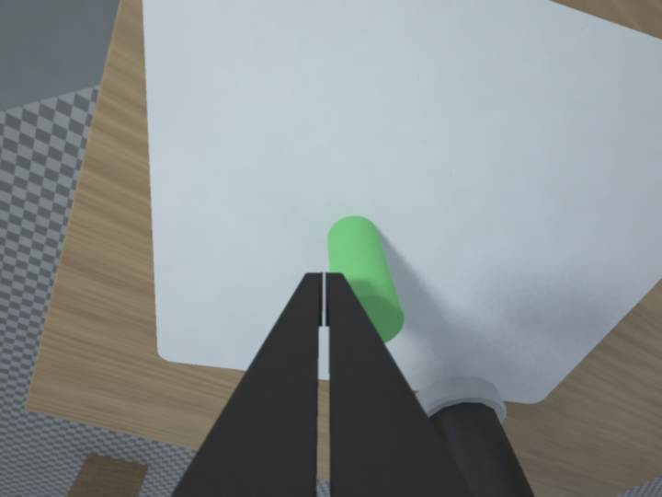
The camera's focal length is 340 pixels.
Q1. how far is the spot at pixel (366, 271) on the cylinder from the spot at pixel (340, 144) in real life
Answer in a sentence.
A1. The segment joining the spot at pixel (366, 271) on the cylinder and the spot at pixel (340, 144) has a length of 7.7 centimeters.

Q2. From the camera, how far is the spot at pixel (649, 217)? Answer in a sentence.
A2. Along the camera's viewing axis, the spot at pixel (649, 217) is 23.1 centimeters out.

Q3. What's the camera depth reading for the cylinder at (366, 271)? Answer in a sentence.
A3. The cylinder at (366, 271) has a depth from the camera of 17 centimeters.

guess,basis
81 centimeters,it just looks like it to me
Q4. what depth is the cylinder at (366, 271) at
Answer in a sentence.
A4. The cylinder at (366, 271) is at a depth of 17 centimeters.

